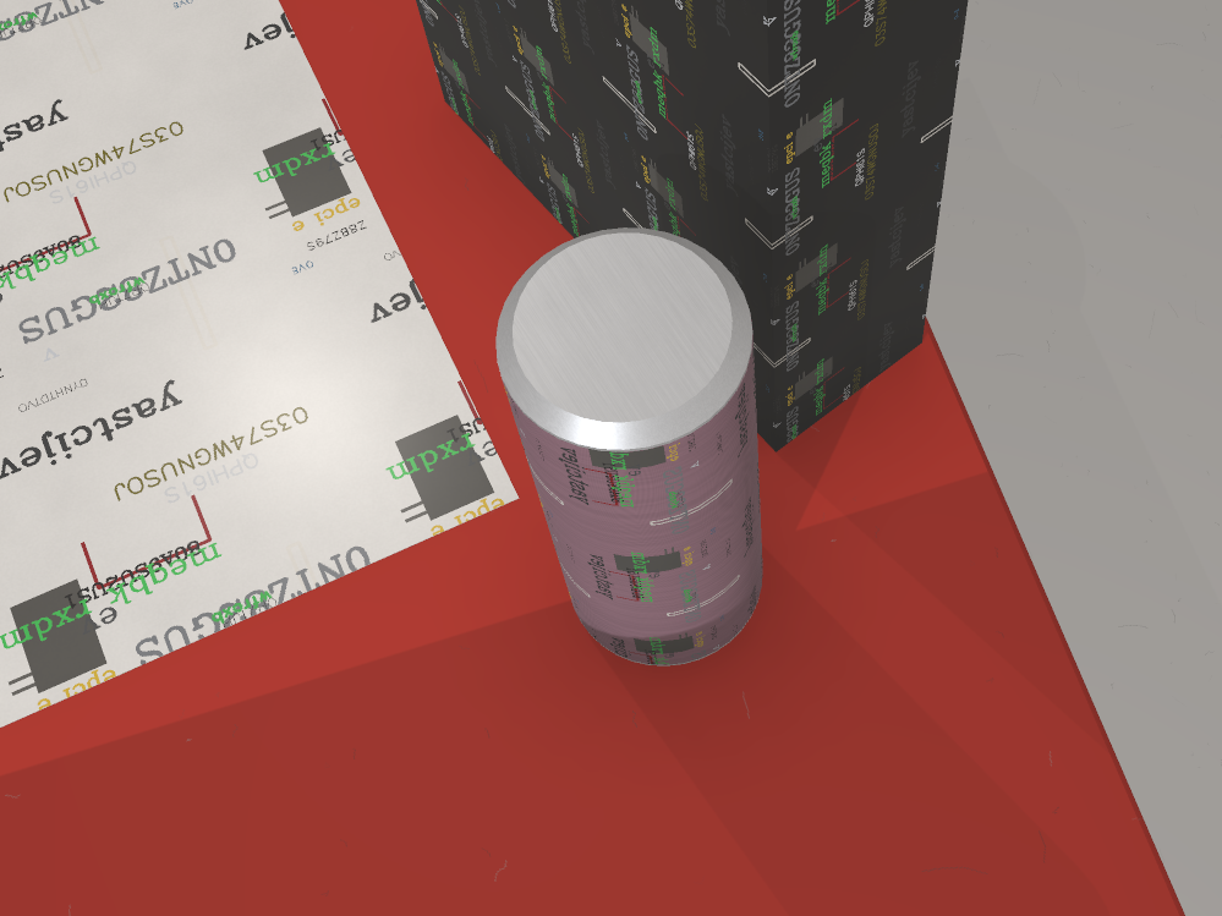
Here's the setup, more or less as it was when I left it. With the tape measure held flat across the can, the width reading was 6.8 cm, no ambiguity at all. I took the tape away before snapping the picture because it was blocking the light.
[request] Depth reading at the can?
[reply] 45.5 cm
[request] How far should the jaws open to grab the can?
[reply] 6.8 cm
